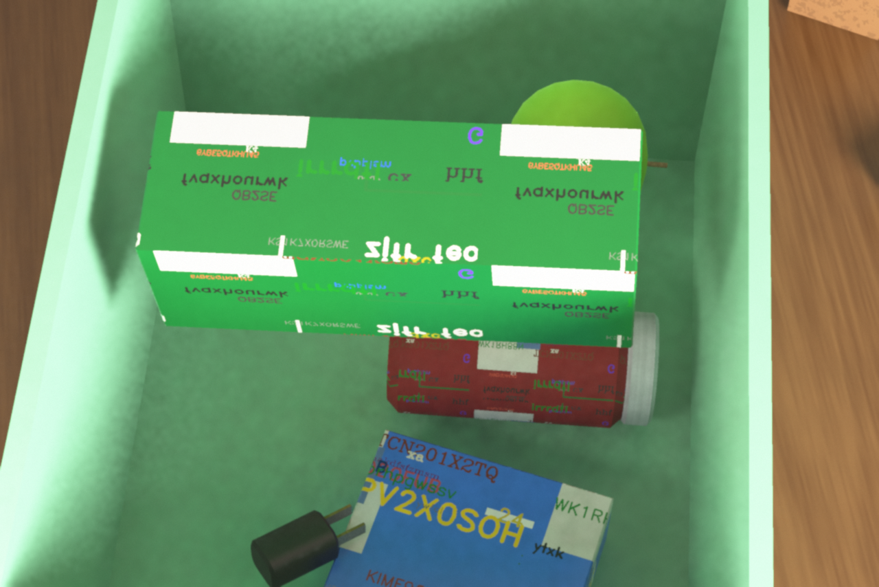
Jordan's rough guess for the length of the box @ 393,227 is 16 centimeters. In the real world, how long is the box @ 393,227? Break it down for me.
Depth: about 89.6 cm
Edge pixels: (140, 218), (638, 238)
Size in the image = sqrt((638 - 140)^2 + (238 - 218)^2) = 498 px
Focal length: about 2130 px
Actual size = depth * size in the image / focal length = 89.6 * 498 / 2130 = 20.9 cm
